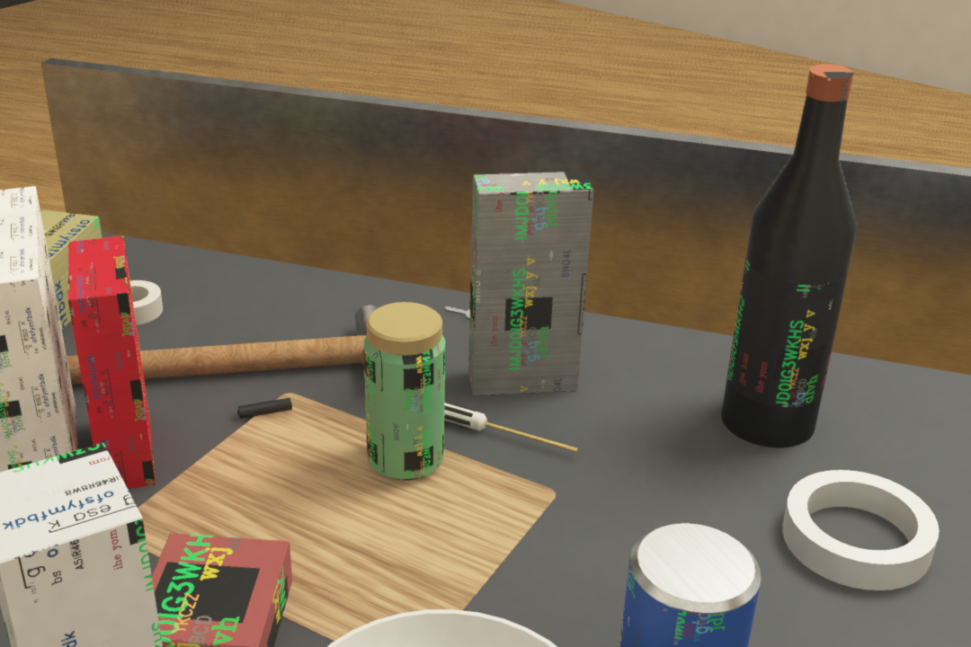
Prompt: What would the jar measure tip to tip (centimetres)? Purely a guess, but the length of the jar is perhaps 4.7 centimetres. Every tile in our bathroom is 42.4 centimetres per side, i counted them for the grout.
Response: It comes to about 13.7 centimeters.

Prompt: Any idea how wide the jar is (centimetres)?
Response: My estimate is 5.9 centimeters.

